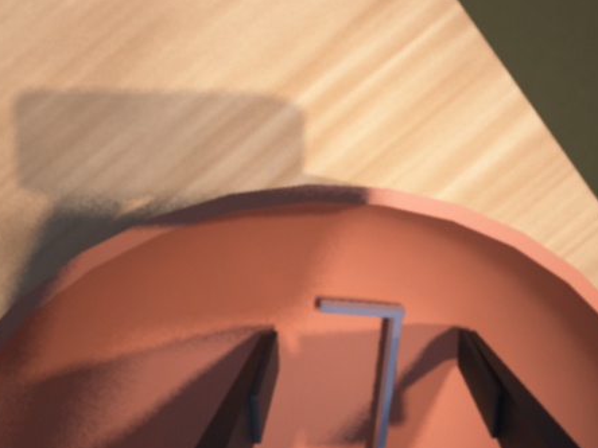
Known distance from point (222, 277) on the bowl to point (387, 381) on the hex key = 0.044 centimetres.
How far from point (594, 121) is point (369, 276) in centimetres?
99 centimetres.
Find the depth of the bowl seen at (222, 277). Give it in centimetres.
8.9 centimetres.
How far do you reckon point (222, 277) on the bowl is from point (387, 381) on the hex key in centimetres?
That 0.044 centimetres doesn't fit this picture. I'd estimate 5.2 centimetres.
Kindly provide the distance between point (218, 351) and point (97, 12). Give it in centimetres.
9.5 centimetres.
